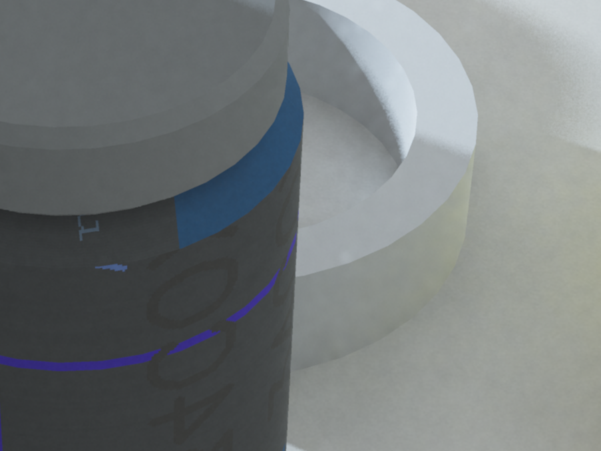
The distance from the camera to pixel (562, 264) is 47.3 cm.
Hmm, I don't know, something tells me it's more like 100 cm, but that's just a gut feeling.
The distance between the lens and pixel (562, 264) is 47.3 cm.
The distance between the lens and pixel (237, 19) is 32.3 cm.
